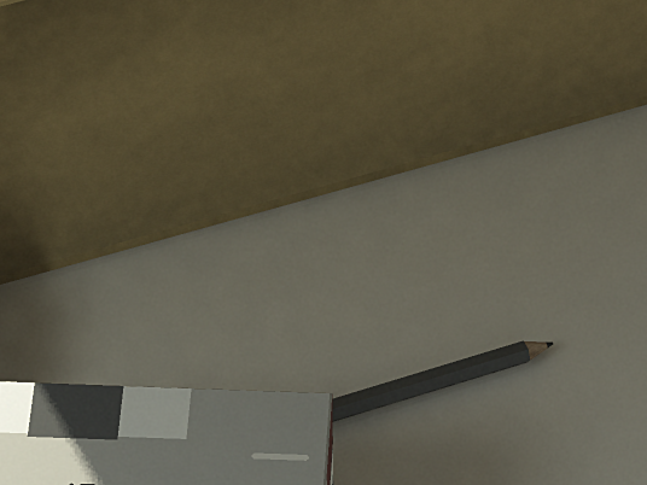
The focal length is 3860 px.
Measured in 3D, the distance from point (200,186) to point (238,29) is 0.11m.
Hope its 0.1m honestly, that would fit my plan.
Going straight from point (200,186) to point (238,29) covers 0.11m.
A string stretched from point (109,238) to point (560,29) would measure 0.18m.
